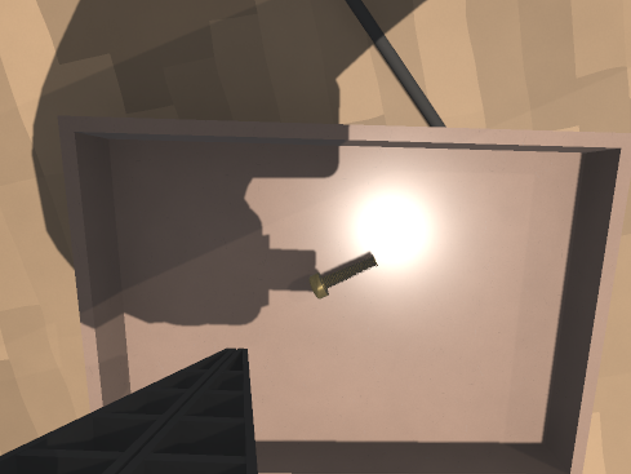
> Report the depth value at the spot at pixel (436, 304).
6.5 inches or so.
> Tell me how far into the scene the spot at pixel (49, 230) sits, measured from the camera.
Looks like 6.9 inches.
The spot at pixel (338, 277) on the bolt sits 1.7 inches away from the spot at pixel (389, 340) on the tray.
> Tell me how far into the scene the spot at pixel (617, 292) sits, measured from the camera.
It's 6.6 inches away.
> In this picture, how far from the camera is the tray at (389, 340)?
Depth: 6.9 inches.
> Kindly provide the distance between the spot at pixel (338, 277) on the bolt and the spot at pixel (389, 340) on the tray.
The stated value is 1.7 inches.
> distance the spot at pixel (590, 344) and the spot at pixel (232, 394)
Straight line: 6.1 inches.
